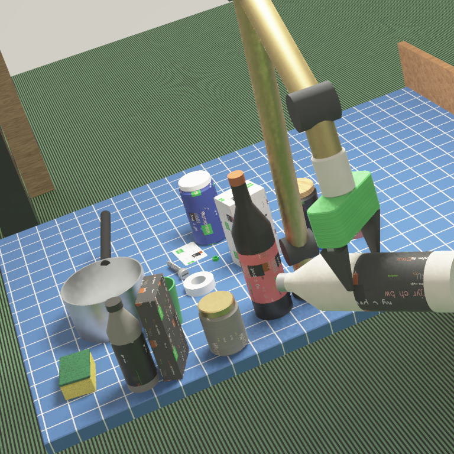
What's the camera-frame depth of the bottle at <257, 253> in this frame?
182 cm
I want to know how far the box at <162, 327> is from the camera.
174 cm
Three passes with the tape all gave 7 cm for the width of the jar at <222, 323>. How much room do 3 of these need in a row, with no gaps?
21 cm
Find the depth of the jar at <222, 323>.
171 cm
